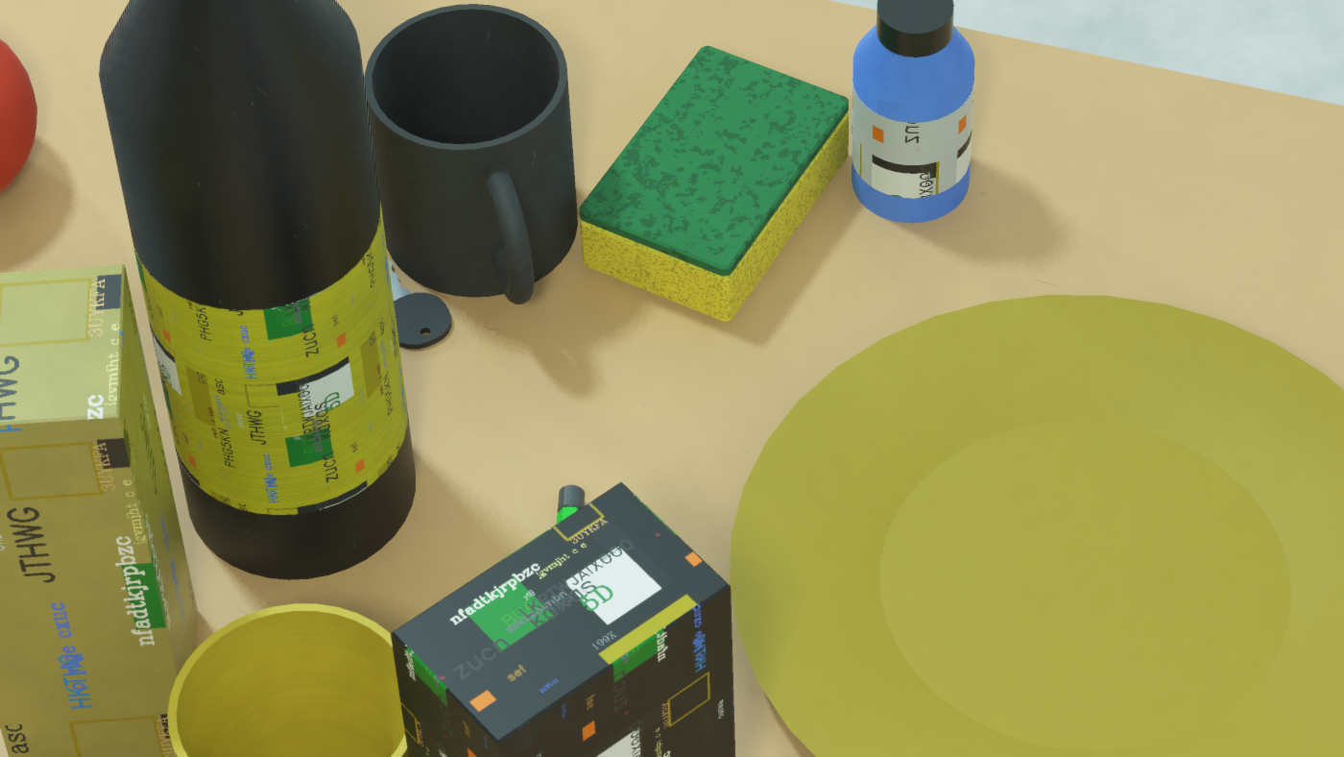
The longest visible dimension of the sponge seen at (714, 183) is 0.11 metres.
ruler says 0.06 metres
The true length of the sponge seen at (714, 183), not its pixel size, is 0.06 metres.
